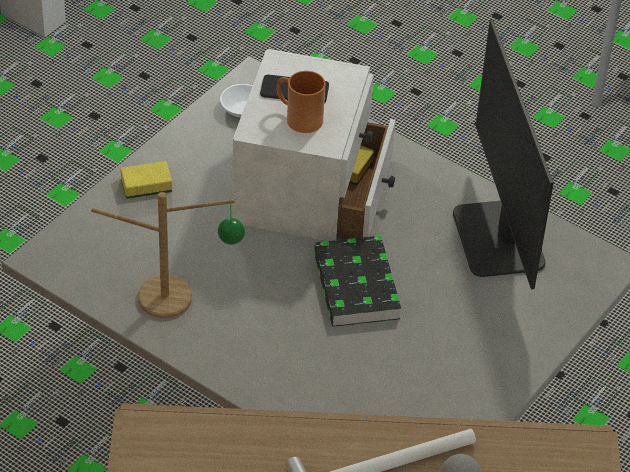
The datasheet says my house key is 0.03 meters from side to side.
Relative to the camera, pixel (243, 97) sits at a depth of 4.52 meters.
